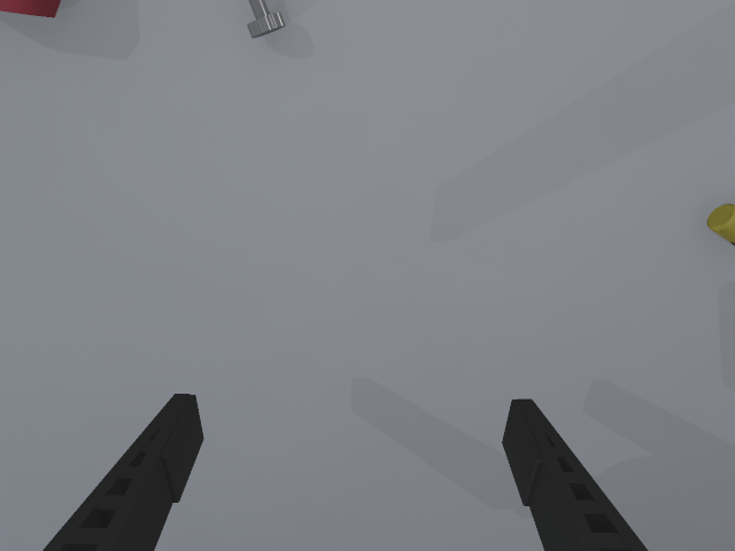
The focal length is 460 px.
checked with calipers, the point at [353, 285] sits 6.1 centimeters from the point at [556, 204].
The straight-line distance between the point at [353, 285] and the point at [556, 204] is 6.1 centimeters.
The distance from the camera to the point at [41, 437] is 15.5 centimeters.
